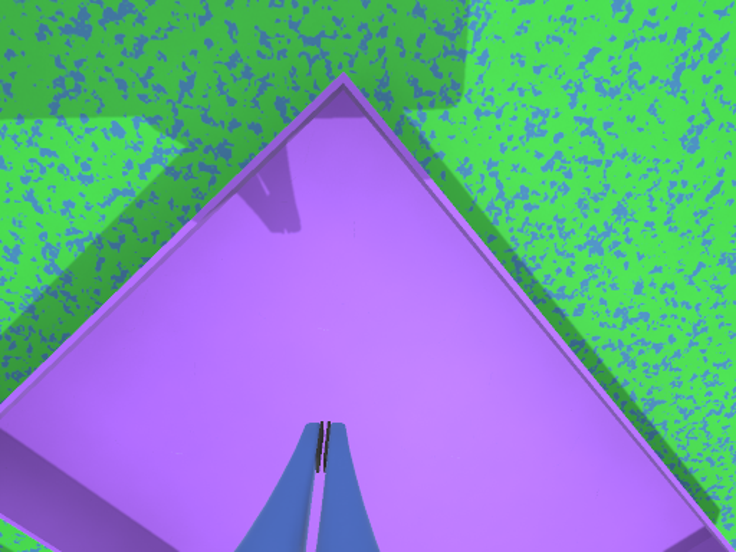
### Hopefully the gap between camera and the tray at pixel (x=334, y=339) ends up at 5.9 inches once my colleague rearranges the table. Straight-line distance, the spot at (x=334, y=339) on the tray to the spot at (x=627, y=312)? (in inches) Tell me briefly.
I get 5 inches.

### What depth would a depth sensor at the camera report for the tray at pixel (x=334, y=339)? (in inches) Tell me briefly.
It's about 7.2 inches away.

